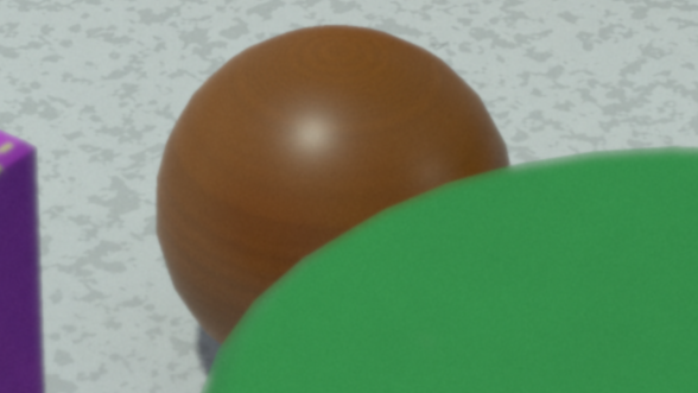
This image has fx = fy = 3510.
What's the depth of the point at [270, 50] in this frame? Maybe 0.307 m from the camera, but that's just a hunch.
0.409 m
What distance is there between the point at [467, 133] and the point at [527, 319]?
0.191 m
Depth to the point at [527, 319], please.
0.214 m
